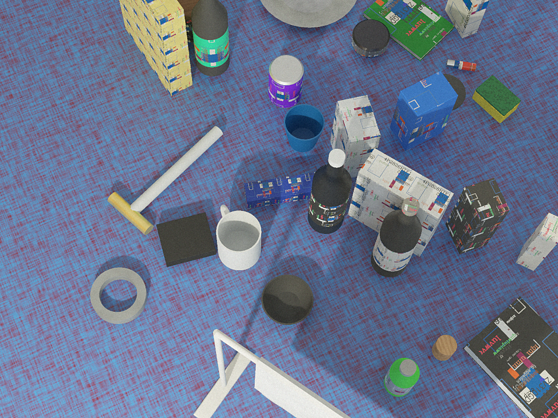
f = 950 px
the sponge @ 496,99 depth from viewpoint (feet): 6.8
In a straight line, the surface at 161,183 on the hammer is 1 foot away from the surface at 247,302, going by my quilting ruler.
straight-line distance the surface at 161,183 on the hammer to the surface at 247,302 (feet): 1
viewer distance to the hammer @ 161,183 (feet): 6.4
